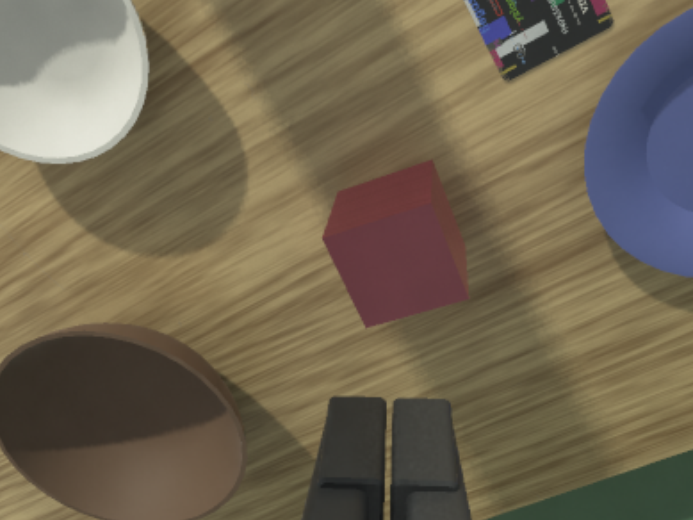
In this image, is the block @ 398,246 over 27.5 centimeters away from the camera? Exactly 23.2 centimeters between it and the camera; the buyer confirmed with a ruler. no
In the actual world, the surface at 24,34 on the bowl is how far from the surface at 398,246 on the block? 16.3 centimeters
